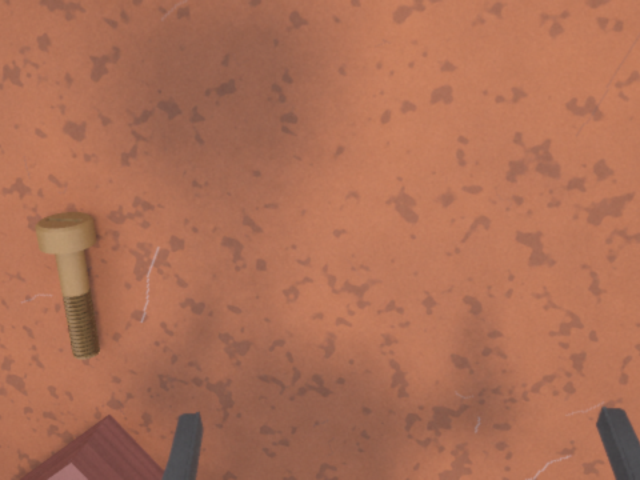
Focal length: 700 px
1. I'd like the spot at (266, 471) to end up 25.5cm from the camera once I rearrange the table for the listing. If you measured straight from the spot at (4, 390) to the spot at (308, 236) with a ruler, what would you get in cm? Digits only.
11.8
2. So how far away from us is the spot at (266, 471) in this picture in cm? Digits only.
21.5
